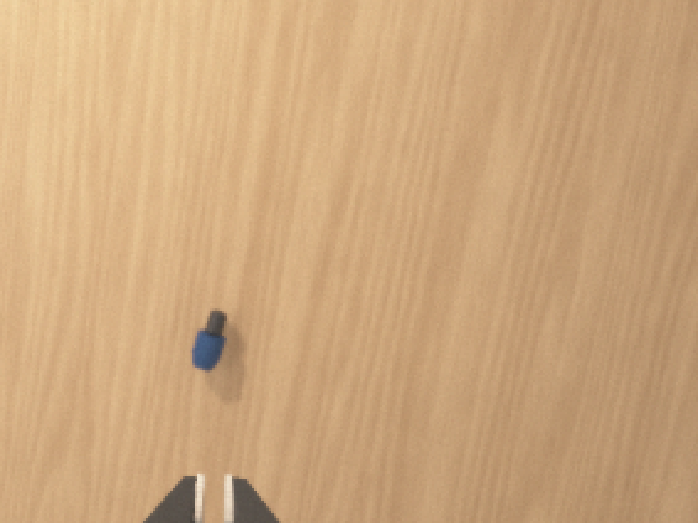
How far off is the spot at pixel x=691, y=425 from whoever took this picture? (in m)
0.473 m
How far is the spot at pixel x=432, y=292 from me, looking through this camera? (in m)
0.45 m
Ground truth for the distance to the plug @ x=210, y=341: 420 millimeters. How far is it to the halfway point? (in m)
0.21 m
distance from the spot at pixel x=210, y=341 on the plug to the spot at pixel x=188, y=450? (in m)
0.075 m
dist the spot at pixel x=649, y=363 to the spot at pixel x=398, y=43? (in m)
0.228 m
